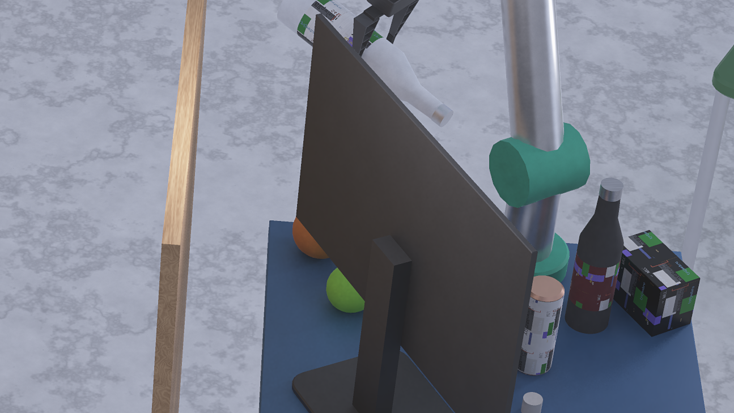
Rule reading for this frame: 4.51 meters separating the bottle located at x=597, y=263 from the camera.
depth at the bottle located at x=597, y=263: 4.51 meters
